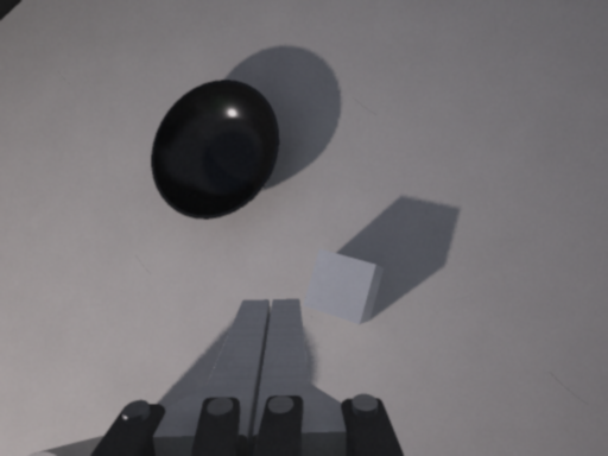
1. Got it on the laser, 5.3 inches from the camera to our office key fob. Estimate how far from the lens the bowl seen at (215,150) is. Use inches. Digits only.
14.1
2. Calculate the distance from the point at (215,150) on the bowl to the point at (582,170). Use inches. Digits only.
11.1
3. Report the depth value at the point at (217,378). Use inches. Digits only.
3.3
